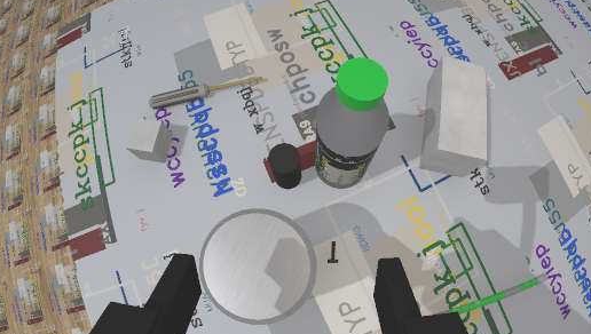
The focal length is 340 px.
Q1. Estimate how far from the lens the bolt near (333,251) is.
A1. 29.8 centimeters

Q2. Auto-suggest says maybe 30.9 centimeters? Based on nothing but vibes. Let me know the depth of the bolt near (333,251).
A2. 29.8 centimeters

